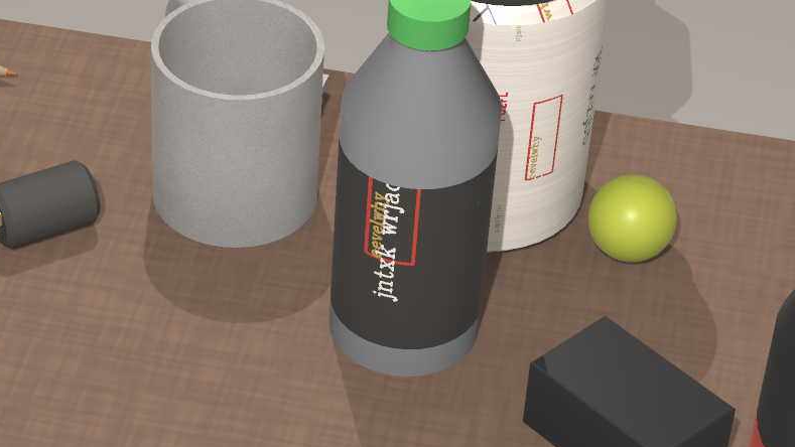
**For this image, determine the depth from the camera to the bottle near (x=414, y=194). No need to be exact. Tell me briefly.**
Roughly 100 cm from the viewpoint.

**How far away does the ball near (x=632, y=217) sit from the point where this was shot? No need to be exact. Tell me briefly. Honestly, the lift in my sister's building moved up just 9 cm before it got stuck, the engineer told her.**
Around 109 cm.

